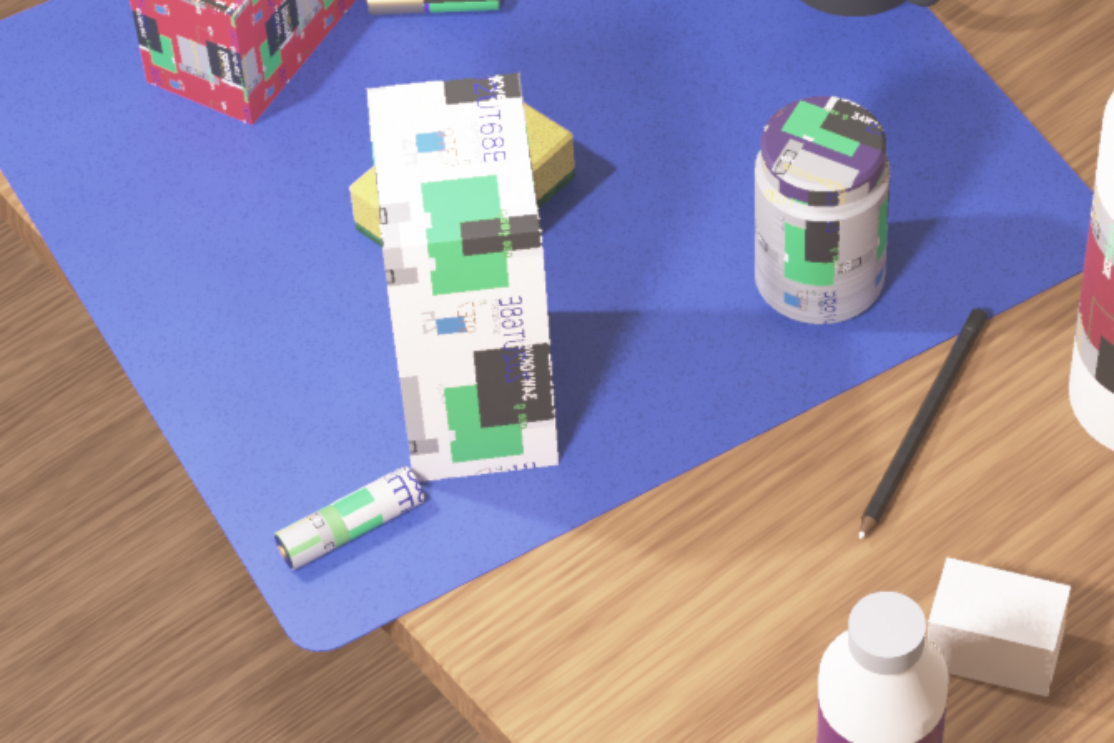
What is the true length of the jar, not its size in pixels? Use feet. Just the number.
0.4
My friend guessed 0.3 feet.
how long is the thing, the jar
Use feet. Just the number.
0.4
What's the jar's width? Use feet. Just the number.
0.2
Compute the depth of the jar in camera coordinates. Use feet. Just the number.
4.7
